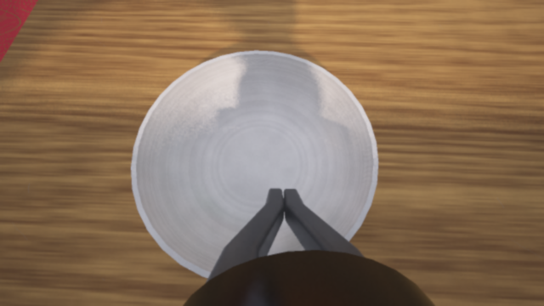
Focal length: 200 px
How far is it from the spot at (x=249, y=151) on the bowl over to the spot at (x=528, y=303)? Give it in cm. 23.1
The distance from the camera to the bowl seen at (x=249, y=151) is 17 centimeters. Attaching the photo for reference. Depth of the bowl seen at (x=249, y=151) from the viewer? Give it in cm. 17
